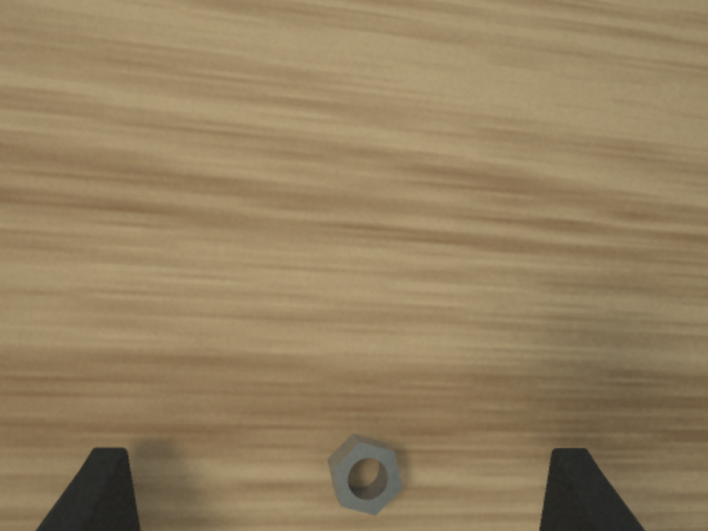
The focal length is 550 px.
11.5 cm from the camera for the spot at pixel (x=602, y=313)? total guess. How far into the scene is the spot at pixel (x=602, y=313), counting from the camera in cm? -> 16.2 cm
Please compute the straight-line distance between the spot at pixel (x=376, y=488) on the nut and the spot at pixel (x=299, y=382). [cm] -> 3.3 cm
